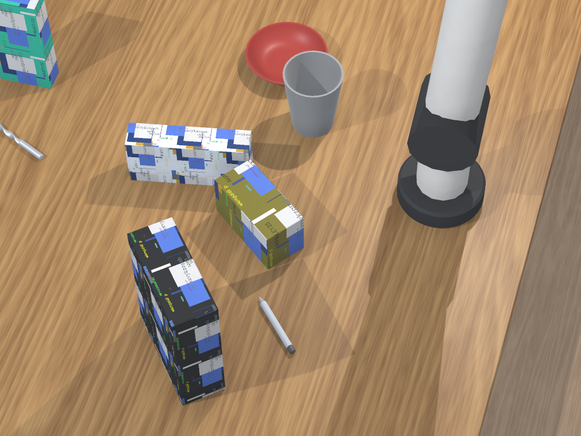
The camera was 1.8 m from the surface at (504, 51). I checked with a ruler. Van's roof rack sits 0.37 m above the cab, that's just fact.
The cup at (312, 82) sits 1.73 m from the camera.
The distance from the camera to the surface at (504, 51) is 1.8 m.
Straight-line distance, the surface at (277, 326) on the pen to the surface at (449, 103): 0.29 m.
